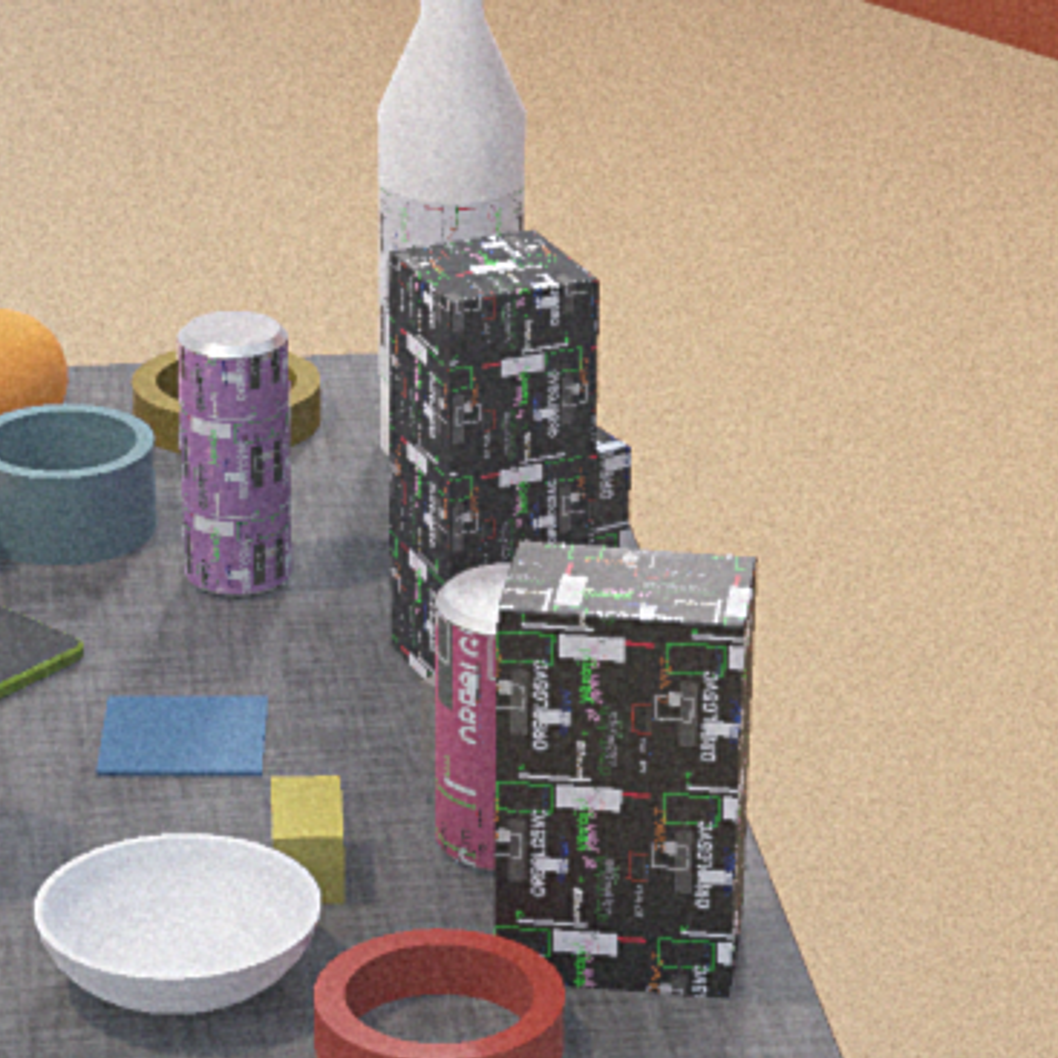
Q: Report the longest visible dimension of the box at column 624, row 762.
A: 0.18m.
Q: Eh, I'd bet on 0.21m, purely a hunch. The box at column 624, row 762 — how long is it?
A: 0.18m.
